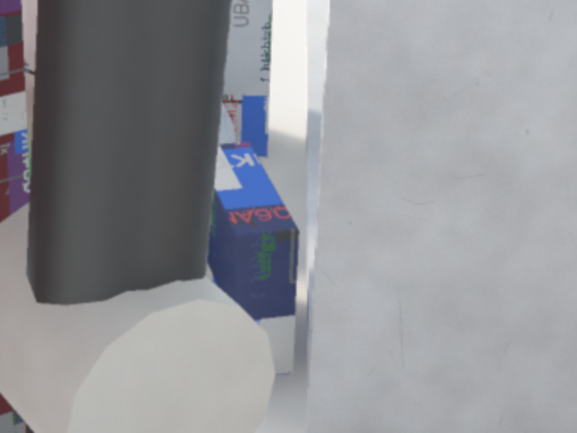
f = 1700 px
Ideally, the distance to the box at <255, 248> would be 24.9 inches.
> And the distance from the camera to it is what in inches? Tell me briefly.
Roughly 26.8 inches.
